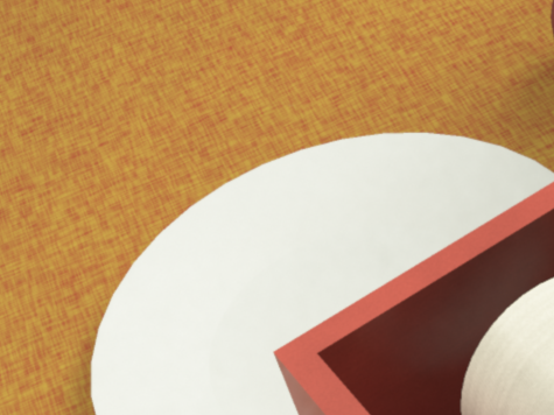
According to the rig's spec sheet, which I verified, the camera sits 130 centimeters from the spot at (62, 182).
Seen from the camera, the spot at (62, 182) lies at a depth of 130 centimeters.
